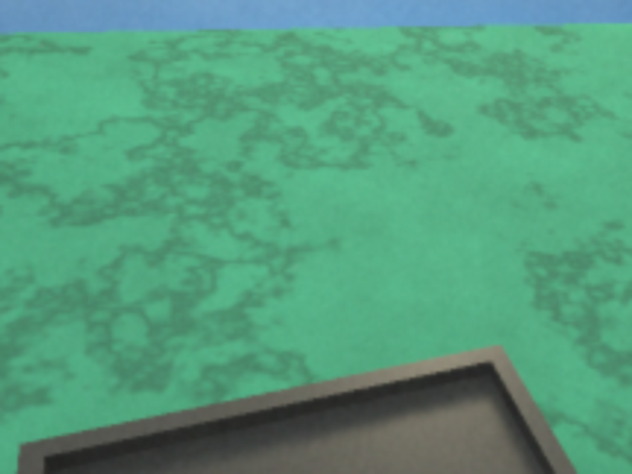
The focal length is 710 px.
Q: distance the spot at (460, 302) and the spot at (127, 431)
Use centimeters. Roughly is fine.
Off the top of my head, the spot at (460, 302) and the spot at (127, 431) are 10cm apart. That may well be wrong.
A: ~14cm.
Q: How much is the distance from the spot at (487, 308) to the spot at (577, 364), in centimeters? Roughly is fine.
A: ~5cm.
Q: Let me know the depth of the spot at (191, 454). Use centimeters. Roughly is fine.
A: ~24cm.
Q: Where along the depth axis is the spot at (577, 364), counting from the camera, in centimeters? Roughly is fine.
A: ~26cm.
